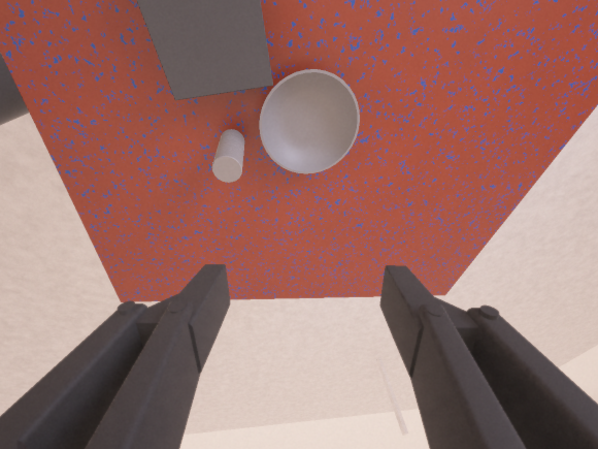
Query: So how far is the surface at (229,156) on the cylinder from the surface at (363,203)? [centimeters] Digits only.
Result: 25.6
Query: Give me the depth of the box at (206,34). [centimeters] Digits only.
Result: 25.4
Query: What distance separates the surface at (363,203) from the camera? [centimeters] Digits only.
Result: 44.8
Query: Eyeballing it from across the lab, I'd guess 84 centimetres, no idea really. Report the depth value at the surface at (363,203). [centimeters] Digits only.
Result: 44.8
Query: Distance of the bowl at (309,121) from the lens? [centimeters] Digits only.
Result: 34.6
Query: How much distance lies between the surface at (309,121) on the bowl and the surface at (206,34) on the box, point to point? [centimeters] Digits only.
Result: 14.7
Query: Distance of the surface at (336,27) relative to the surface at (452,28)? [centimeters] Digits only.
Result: 13.8
